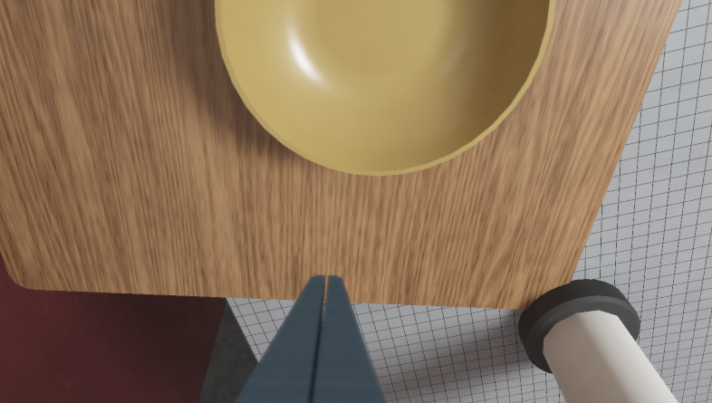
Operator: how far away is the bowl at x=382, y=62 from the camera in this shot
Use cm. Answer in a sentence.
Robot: Seen from the camera, the bowl at x=382, y=62 lies at a depth of 28.1 cm.
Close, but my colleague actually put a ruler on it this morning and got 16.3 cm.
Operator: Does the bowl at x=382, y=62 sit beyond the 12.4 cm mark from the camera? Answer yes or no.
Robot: Yes
